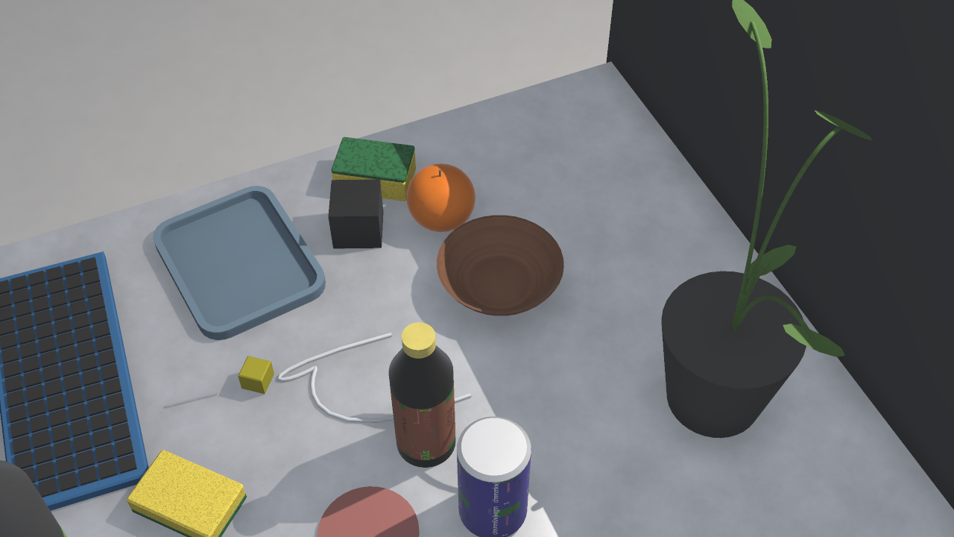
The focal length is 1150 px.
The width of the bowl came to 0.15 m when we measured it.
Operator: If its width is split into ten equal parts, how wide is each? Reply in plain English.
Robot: Going by the figure you gave, it's 0.015 m.
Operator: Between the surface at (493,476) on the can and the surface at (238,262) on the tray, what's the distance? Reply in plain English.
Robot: I get 0.491 m.
